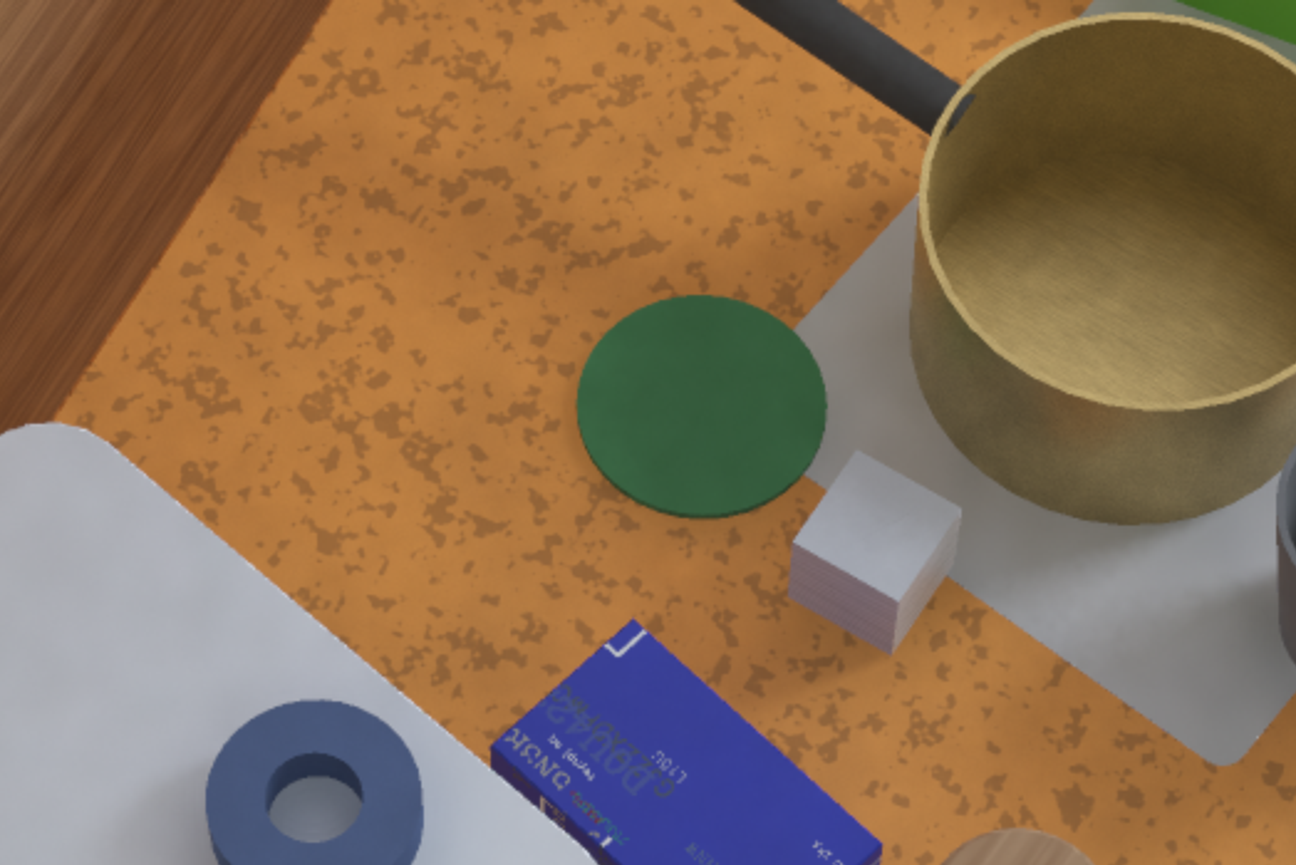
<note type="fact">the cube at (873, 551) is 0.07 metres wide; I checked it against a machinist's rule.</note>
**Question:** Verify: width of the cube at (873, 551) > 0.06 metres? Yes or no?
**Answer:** yes

